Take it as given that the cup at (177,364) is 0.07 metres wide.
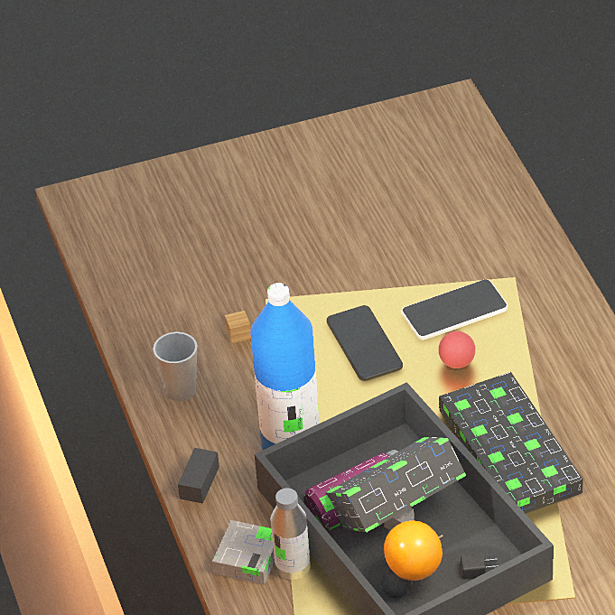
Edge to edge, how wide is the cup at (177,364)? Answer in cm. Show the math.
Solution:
True size = 7.0 cm, as given
Answer: 7.0 cm
